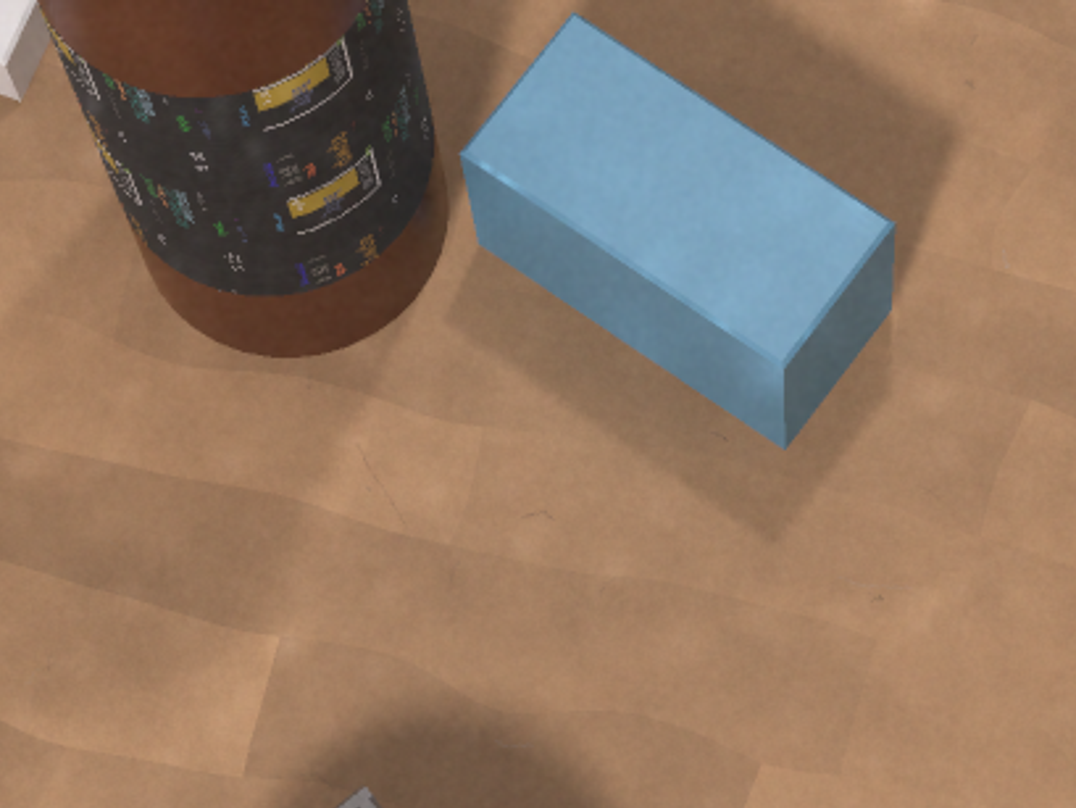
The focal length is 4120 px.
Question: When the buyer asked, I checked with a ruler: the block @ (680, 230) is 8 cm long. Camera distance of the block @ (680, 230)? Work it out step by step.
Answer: Real size = 8.0 cm (as stated)
Opposite edges: (498, 106), (858, 348)
Size in pixels = √((858 − 498)² + (348 − 106)²) = 434 px
Depth = focal length × real size ÷ size in pixels = 4120 × 8.0 ÷ 434 = 75.9 cm
